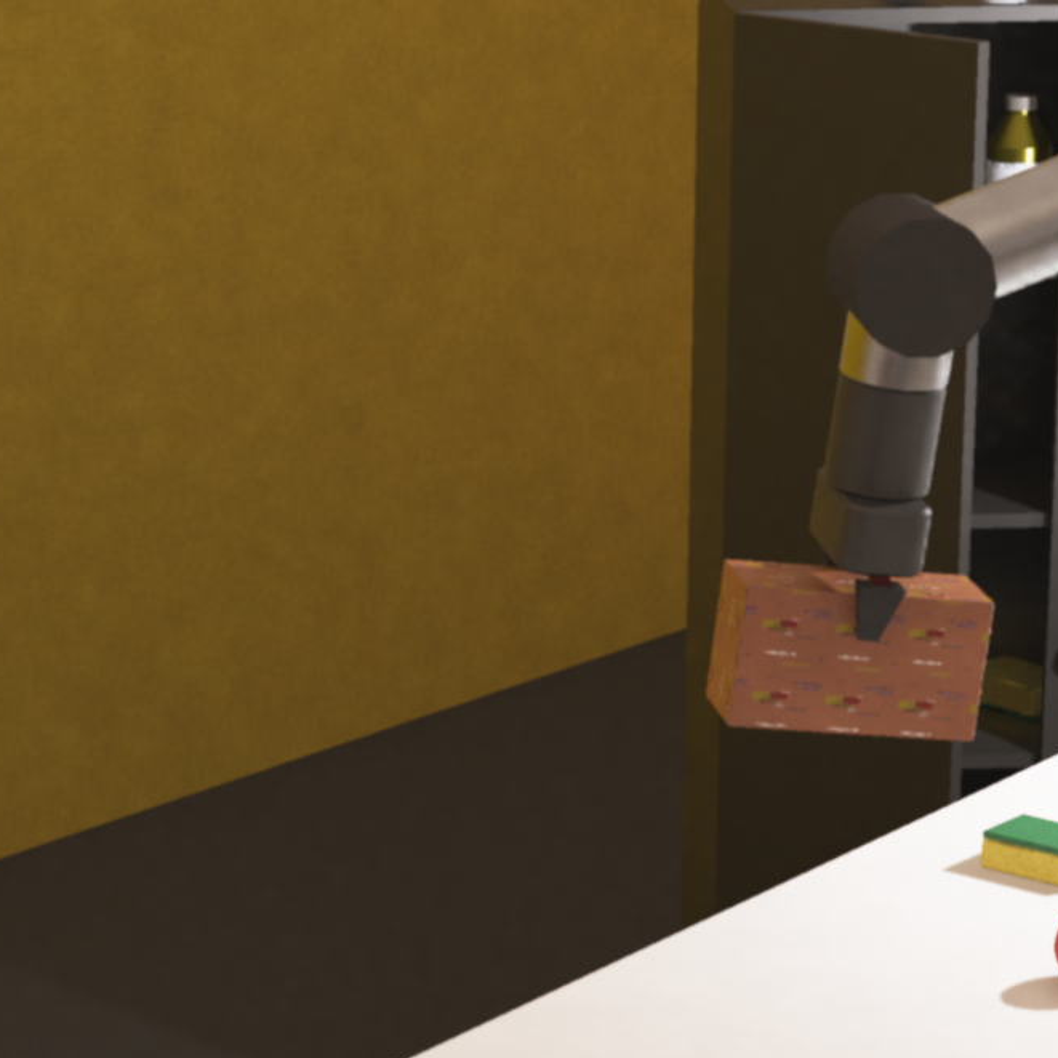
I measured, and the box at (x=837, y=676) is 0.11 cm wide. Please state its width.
I think there's been a mix-up: it looks like 0.11m, not 0.11 cm.
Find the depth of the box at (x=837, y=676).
2.72m.
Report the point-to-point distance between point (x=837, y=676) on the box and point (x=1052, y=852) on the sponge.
It comes to 0.5m.
